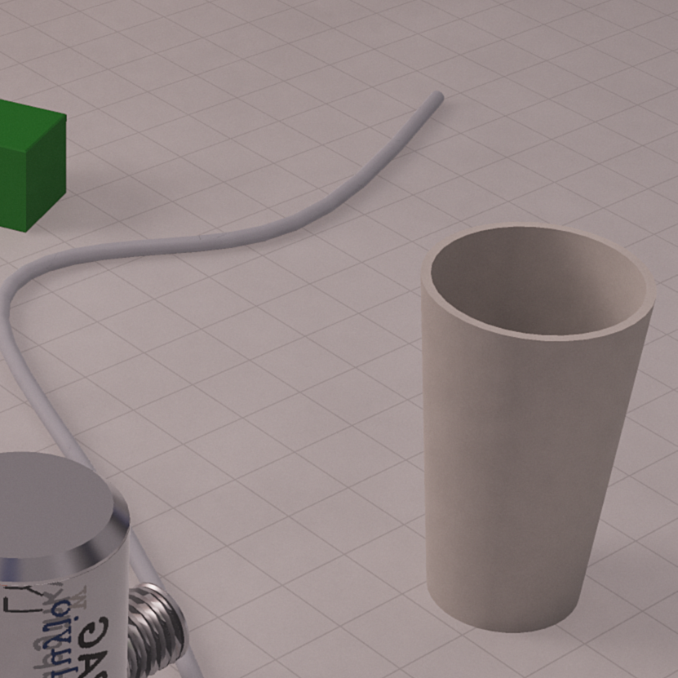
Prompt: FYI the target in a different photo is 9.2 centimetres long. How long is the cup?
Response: 12.6 centimetres.

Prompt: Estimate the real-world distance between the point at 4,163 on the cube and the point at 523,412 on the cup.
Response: 31 centimetres.

